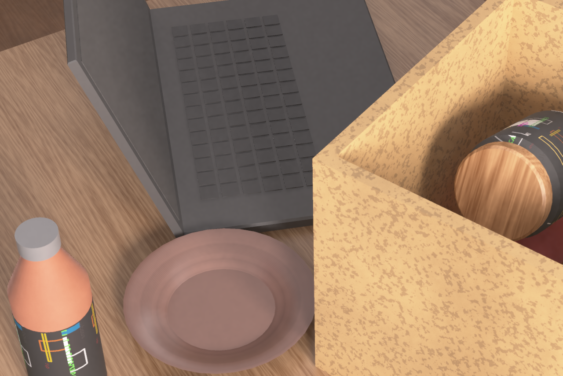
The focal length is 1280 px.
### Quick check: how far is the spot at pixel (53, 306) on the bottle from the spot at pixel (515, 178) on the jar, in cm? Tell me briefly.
Roughly 33.9 cm.

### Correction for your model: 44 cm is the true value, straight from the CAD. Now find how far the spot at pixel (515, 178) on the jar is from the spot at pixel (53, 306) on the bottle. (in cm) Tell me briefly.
44 cm

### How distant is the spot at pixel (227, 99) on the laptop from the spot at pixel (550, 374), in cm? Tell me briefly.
I get 65.8 cm.

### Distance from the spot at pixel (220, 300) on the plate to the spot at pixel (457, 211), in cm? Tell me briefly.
Straight line: 28.1 cm.

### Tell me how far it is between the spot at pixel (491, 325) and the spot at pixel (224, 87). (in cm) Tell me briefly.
Straight line: 63.4 cm.

